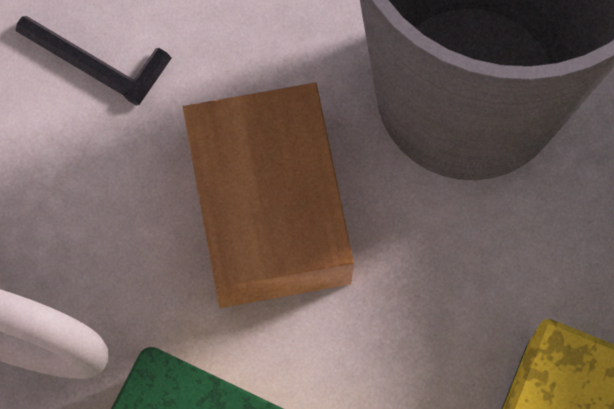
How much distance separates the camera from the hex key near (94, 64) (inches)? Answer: 19.6 inches.
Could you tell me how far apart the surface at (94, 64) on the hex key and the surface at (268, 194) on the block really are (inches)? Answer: 2.8 inches.
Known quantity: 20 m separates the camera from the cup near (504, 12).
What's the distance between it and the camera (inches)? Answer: About 19.8 inches, going by the photo. Is 20 m a typo?
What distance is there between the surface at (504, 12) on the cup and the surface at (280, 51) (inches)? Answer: 2.6 inches.
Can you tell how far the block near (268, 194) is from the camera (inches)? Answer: 18.4 inches.
